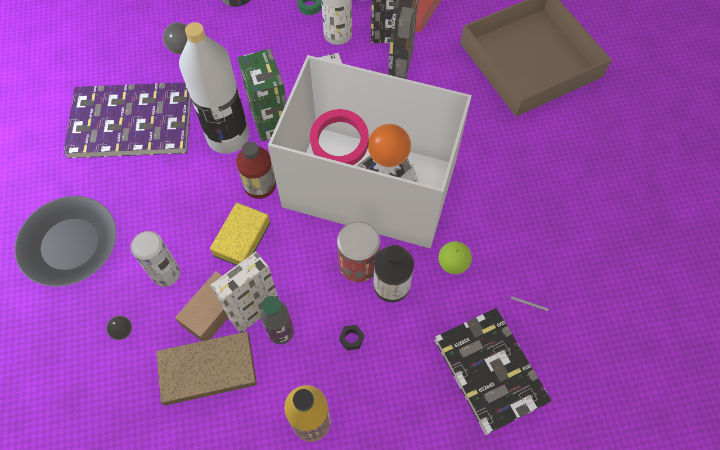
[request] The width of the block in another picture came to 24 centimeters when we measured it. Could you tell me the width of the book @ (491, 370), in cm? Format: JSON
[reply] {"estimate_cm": 12.8}
